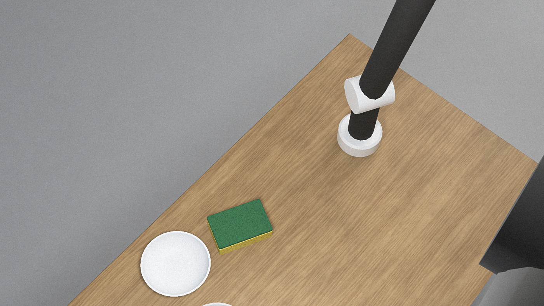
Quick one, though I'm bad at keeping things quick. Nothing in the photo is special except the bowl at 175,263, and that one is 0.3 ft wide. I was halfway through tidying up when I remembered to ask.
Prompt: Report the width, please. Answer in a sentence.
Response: Edge to edge, the bowl at 175,263 spans 0.3 ft.

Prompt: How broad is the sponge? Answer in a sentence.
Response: Edge to edge, the sponge spans 0.2 ft.

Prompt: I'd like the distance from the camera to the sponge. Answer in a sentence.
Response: Relative to the camera, the sponge sits at a depth of 3.8 ft.

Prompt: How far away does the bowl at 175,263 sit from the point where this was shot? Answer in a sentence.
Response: Measured from the camera, the bowl at 175,263 is 3.8 ft away.

